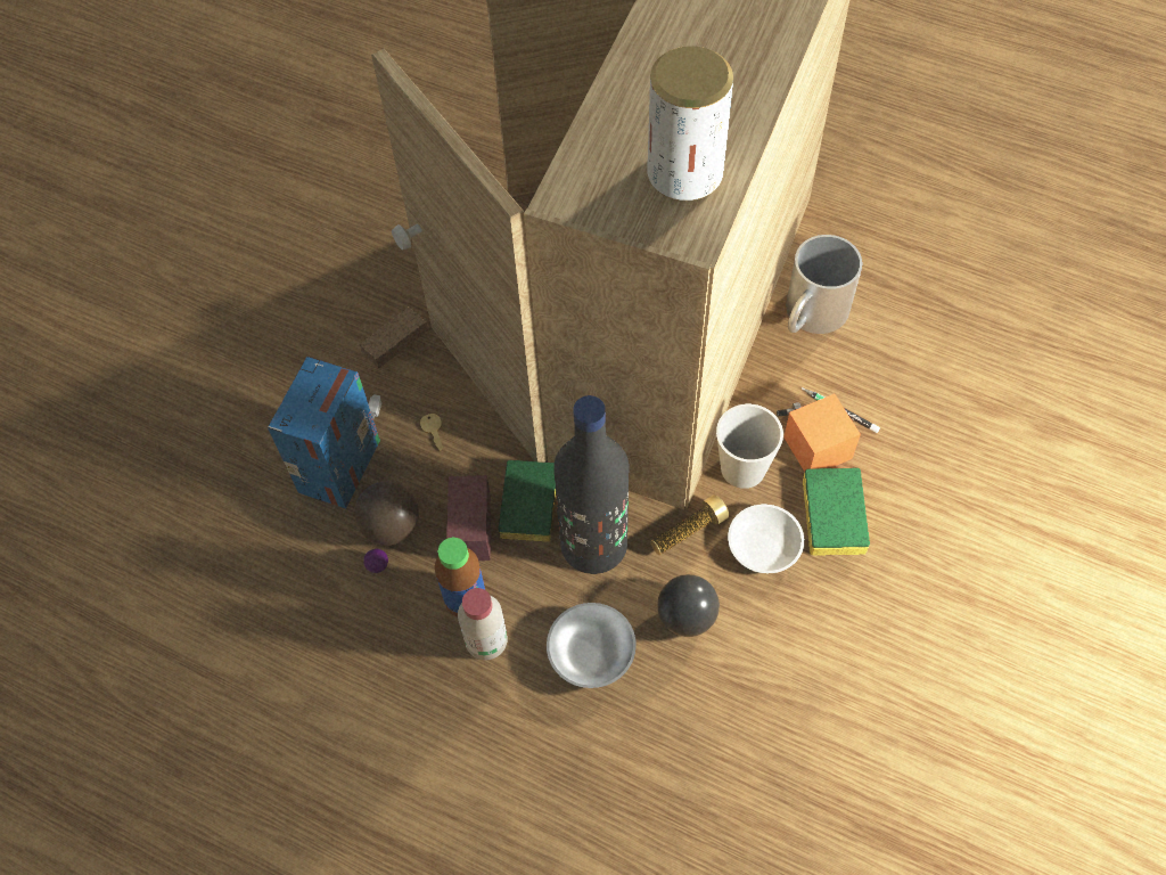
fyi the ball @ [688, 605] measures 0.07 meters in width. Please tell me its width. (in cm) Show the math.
Physical size ~ 7.0 cm (from the question)
No estimate is needed, so the answer is 7.0 cm.
